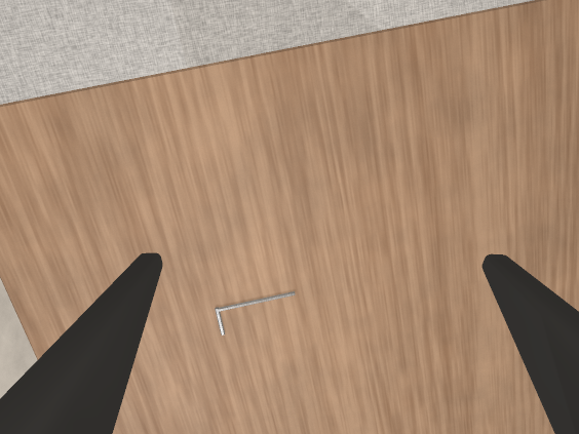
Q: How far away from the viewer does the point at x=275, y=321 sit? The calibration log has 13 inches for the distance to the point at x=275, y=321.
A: 13 inches.
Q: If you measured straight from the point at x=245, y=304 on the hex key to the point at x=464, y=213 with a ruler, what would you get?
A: 8.1 inches.
